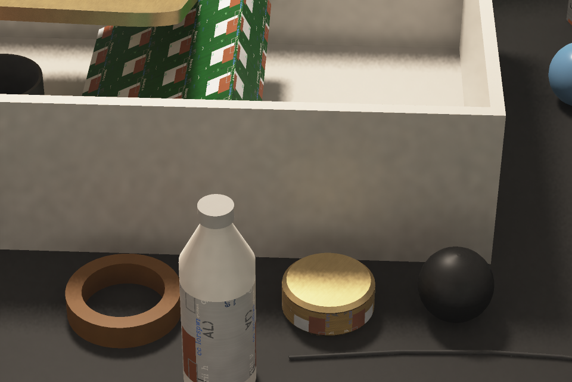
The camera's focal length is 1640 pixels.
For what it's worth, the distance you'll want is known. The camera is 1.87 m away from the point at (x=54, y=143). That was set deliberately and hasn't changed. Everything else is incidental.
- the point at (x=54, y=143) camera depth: 1.87 m
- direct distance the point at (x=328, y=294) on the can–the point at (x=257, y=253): 0.15 m
